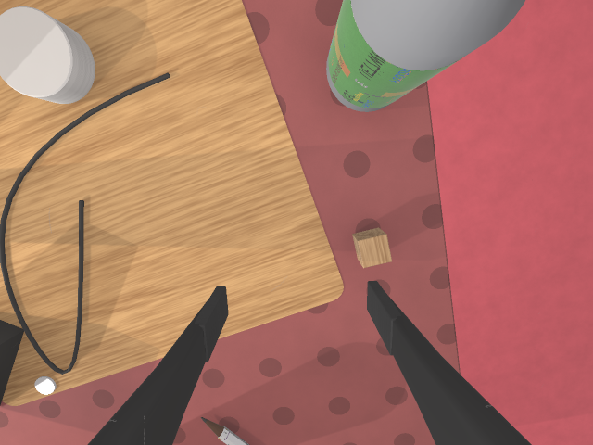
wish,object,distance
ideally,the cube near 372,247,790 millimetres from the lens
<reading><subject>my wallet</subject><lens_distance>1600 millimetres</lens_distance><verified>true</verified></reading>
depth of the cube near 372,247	211 millimetres
